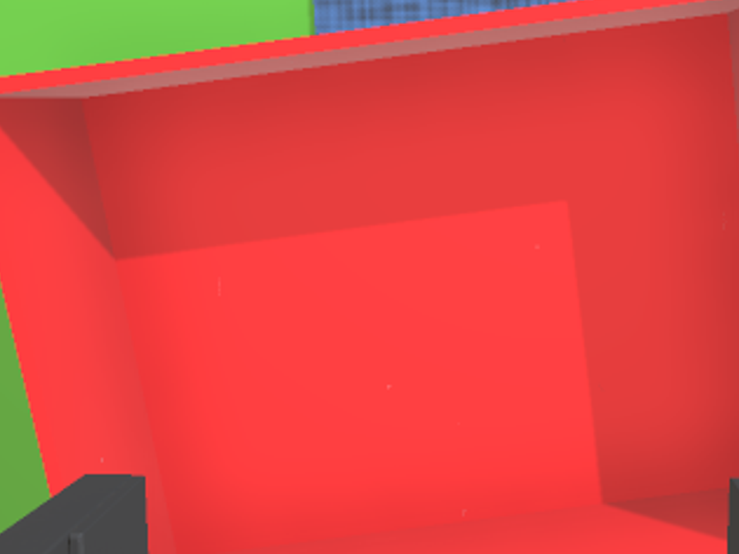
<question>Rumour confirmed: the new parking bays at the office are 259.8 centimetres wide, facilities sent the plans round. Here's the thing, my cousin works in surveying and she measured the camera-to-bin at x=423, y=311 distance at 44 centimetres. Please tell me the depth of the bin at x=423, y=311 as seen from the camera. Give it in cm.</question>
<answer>44 centimetres.</answer>
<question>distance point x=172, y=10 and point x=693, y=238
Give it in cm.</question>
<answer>29.7 centimetres.</answer>
